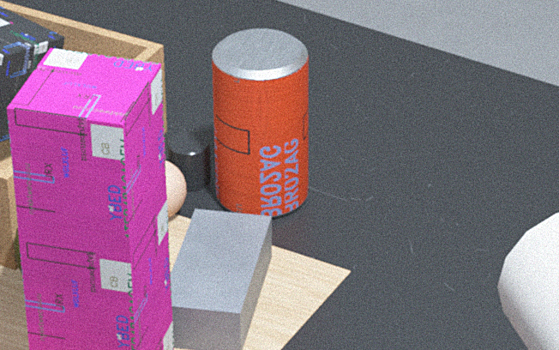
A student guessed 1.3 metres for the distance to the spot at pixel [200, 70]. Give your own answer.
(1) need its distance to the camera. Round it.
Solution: 1.7 metres.
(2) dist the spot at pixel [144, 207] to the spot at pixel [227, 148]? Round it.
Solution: 0.2 metres.
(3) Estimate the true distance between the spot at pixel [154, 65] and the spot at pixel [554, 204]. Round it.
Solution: 0.4 metres.
